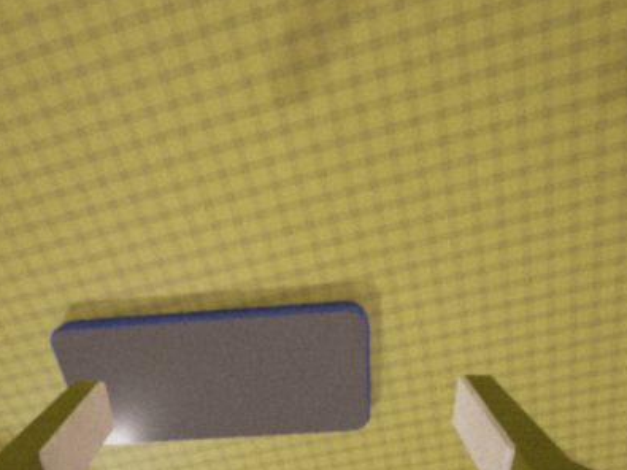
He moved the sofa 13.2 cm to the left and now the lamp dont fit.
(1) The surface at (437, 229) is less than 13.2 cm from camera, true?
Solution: No
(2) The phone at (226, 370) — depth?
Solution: About 16.3 cm.
